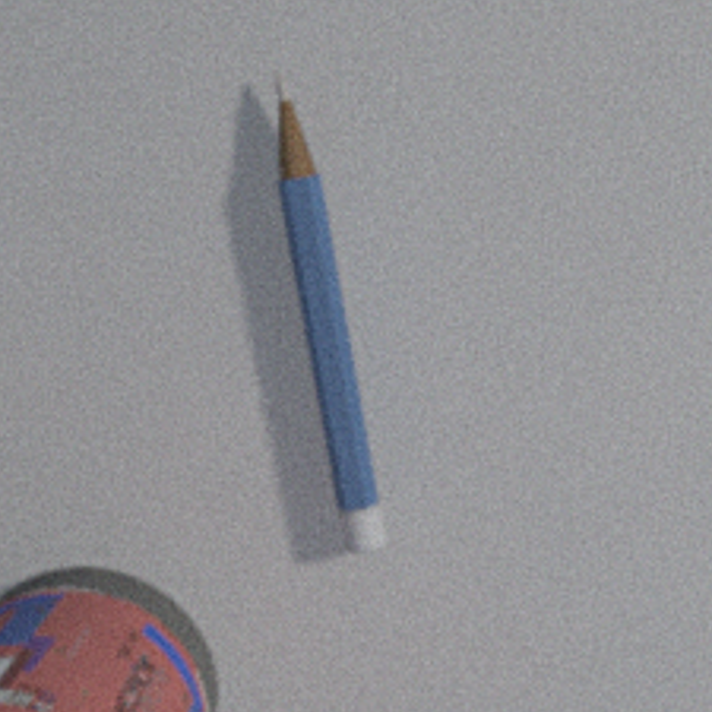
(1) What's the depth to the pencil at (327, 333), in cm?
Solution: 34.1
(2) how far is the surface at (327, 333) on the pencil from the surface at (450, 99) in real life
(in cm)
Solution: 5.5
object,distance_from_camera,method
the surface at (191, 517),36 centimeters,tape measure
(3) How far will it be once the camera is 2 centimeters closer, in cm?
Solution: 34
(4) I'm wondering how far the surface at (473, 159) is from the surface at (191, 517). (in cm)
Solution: 10.1
